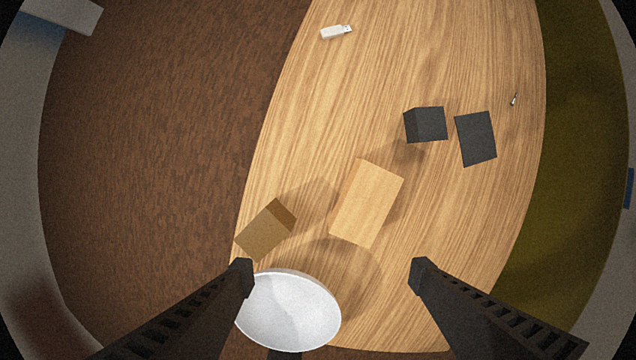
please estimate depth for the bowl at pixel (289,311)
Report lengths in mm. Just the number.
304

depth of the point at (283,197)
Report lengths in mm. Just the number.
284

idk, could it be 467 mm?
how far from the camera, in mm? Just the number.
284

